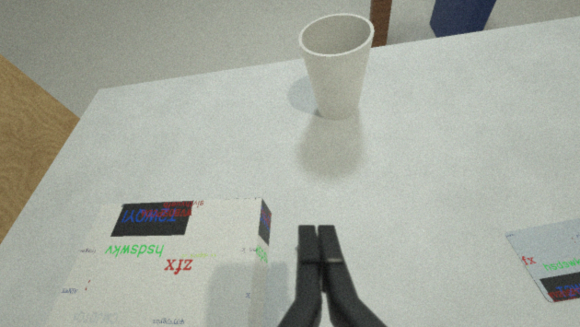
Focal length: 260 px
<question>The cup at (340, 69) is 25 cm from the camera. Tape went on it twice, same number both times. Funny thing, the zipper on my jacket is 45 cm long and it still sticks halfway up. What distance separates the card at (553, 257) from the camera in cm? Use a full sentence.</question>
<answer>The scene depth at the card at (553, 257) is 20.3 centimeters.</answer>
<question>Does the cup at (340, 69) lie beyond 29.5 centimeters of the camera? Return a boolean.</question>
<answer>False</answer>
